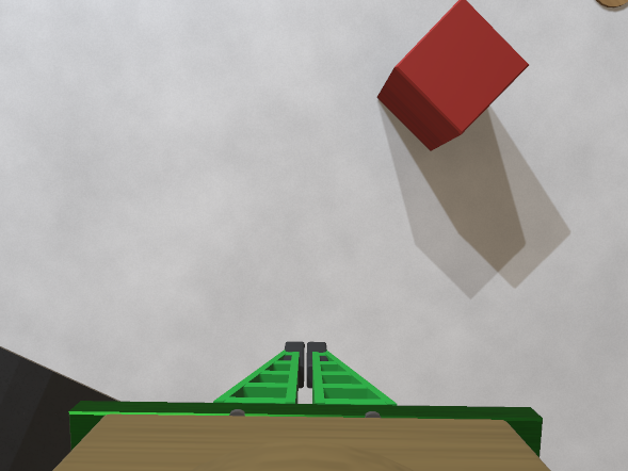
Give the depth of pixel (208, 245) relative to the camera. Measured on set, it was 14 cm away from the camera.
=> Depth: 14 cm.
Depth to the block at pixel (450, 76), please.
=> 11.1 cm.
